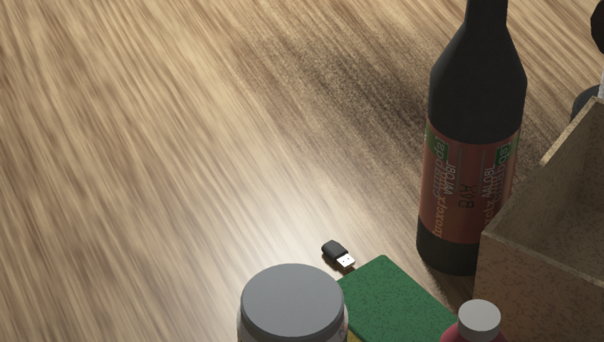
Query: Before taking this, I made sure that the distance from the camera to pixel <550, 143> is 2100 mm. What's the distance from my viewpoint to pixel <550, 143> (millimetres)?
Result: 2100 mm, going by the figure you gave.
